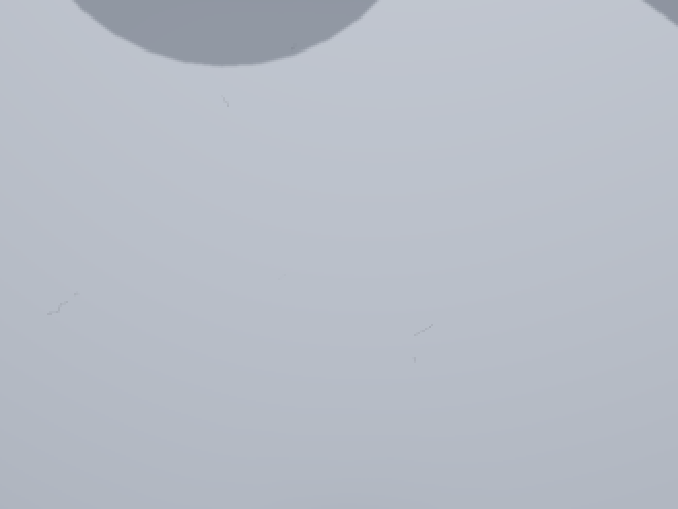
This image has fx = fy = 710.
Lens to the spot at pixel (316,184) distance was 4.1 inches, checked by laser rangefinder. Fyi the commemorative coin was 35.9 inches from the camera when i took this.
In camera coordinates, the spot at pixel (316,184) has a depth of 4.1 inches.
